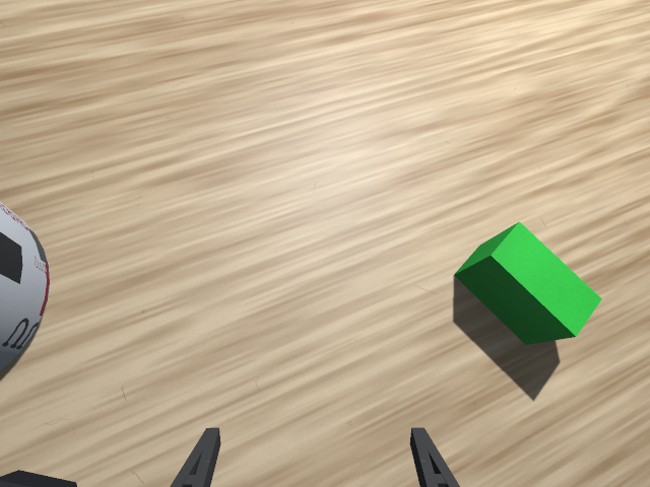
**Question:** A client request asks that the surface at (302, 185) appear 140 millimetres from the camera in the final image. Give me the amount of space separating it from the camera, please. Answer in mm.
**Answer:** 198 millimetres

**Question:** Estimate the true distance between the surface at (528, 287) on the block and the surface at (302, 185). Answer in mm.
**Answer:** 100 millimetres

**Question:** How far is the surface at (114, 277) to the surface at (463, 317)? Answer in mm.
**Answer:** 142 millimetres

